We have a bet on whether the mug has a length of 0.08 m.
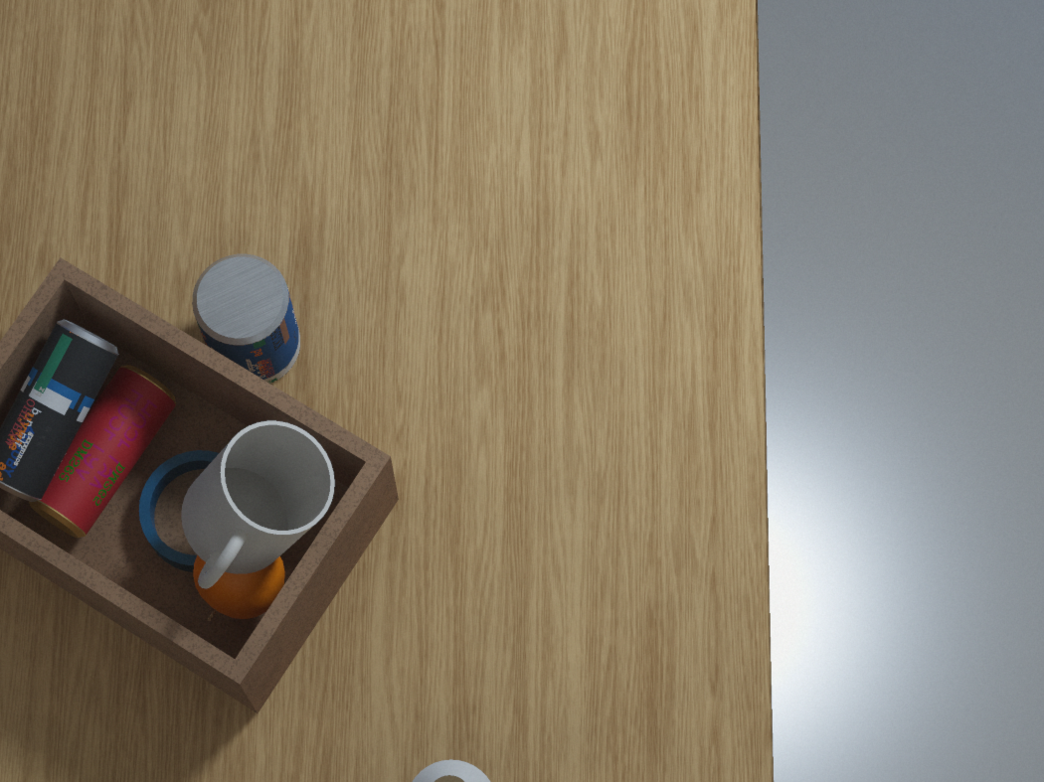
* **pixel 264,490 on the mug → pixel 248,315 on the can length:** 0.13 m.
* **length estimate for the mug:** 0.13 m.
